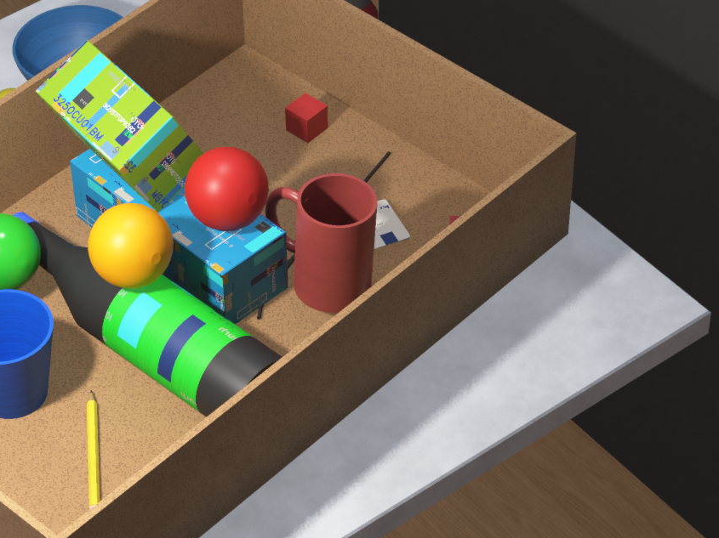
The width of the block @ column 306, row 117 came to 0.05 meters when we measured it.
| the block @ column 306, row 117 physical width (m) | 0.05 |
